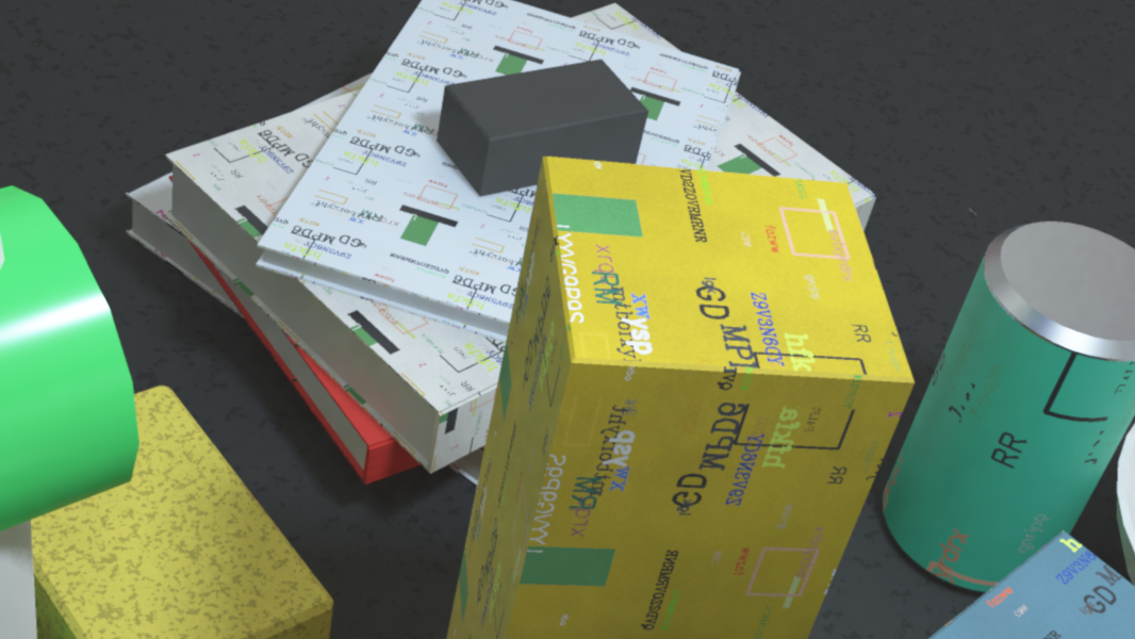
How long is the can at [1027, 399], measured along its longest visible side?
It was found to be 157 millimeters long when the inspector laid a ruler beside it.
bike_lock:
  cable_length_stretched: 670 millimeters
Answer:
157 millimeters
